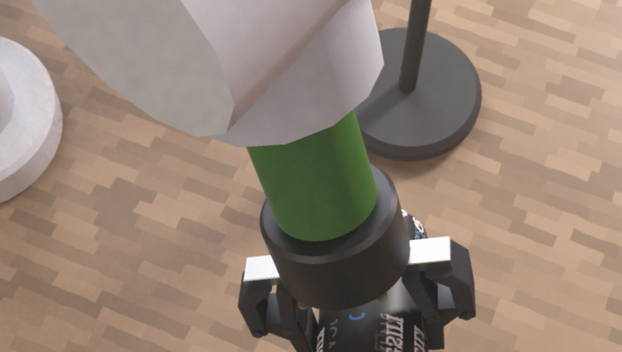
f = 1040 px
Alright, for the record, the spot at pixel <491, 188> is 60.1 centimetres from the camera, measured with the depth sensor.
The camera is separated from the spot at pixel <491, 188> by 60.1 centimetres.
